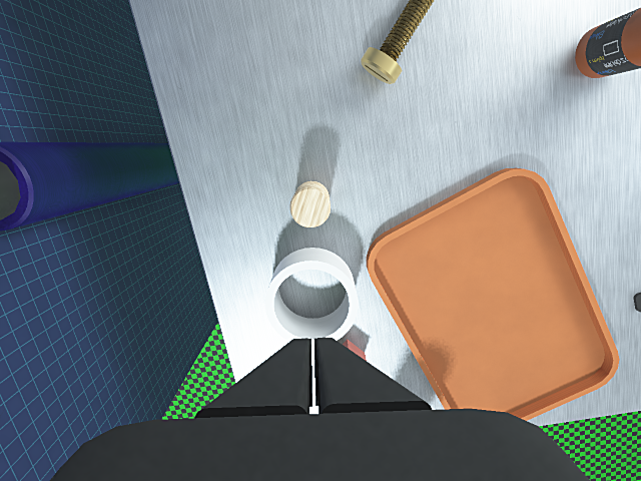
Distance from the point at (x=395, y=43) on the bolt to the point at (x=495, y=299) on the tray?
It comes to 11.4 inches.
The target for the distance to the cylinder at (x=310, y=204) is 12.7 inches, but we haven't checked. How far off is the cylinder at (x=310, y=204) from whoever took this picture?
Approximately 13.3 inches.
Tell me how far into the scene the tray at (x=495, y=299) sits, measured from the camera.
Maybe 16.6 inches.
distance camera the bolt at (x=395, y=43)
13.2 inches, roughly.
